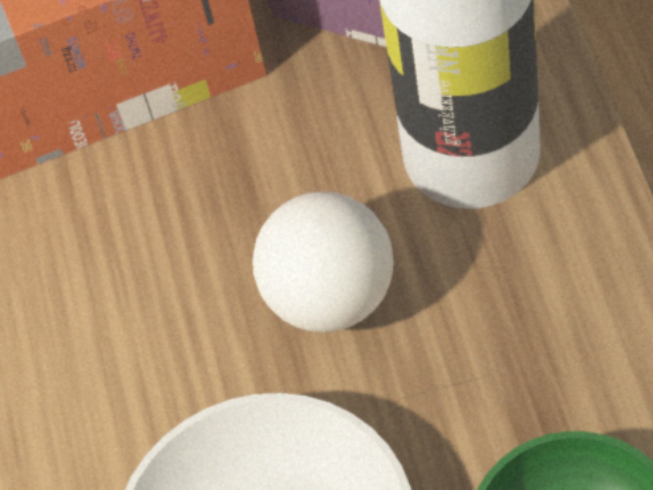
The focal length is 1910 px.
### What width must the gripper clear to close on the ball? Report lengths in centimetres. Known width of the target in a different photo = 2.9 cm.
~5.5 centimeters

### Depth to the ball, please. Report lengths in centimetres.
~74.4 centimeters

